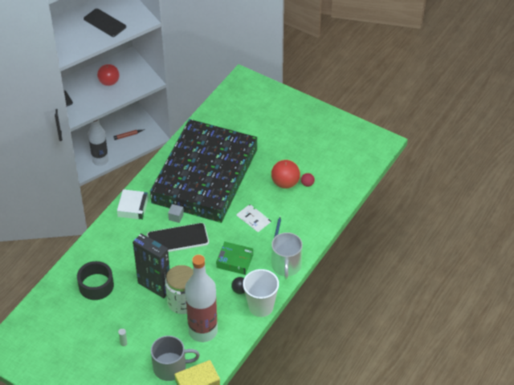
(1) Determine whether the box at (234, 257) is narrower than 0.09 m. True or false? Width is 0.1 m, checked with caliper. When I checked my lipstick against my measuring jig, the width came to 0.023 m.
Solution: False
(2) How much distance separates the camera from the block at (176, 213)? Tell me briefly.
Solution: The camera is 4.17 m from the block at (176, 213).
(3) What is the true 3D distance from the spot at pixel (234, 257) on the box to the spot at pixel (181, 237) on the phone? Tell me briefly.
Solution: Straight line: 0.21 m.
